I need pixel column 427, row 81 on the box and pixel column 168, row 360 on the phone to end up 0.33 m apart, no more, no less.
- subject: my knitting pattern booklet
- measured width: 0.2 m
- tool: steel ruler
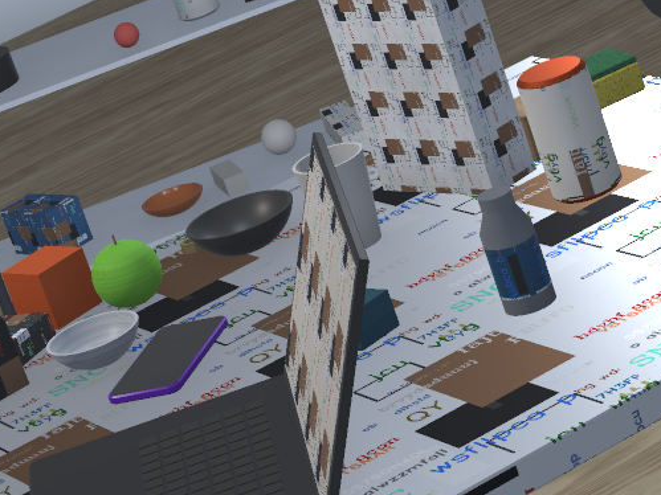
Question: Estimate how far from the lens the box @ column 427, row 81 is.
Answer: Approximately 3.12 m

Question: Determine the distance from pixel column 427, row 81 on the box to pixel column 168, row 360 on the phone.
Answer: Approximately 0.38 m

